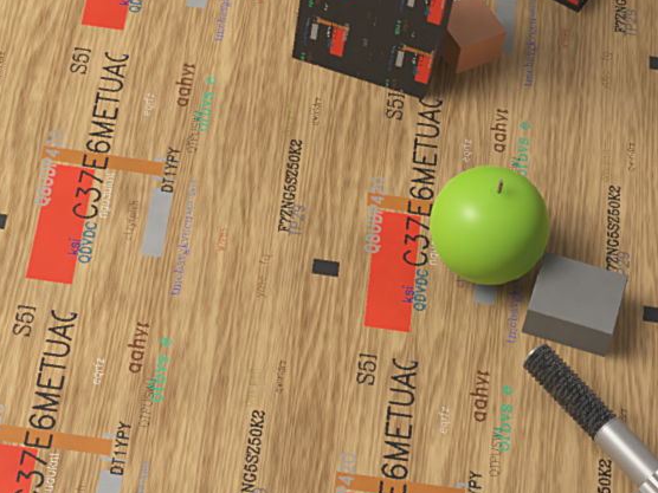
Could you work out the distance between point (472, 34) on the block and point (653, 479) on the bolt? About 0.34 m.
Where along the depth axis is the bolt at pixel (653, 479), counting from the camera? About 1.31 m.
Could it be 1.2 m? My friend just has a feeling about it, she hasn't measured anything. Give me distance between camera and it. About 1.31 m.
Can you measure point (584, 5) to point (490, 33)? About 0.09 m.
